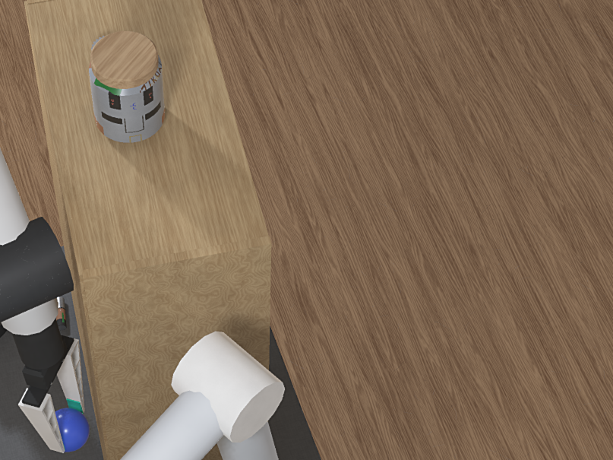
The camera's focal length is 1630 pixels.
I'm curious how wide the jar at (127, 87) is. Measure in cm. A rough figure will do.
8cm

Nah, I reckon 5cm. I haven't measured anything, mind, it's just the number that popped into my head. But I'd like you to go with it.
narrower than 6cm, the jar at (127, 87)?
Nope

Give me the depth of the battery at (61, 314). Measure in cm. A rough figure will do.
239cm

